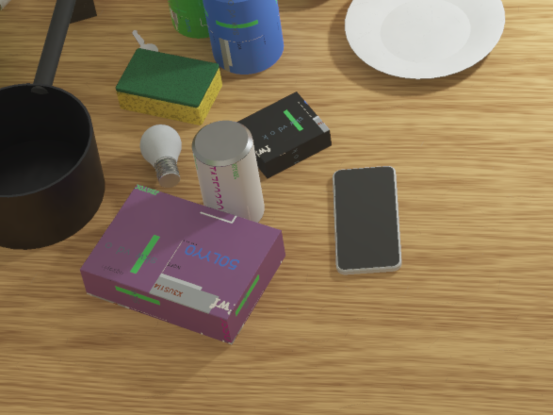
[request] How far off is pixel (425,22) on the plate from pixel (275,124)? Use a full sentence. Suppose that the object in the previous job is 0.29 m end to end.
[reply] Taking depth into account, pixel (425,22) on the plate and pixel (275,124) are 0.25 m apart.
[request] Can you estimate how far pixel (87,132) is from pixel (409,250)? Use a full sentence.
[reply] Measured point to point, pixel (409,250) and pixel (87,132) are 0.39 m apart.
